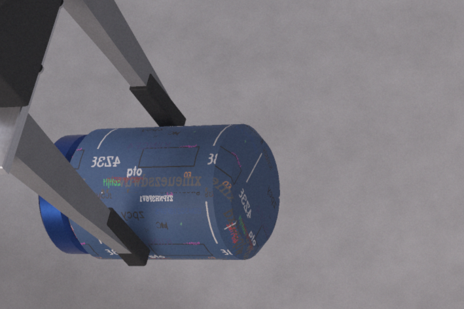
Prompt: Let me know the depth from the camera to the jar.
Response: about 90.1 centimeters

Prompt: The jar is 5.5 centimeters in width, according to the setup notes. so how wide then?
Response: 5.5 centimeters

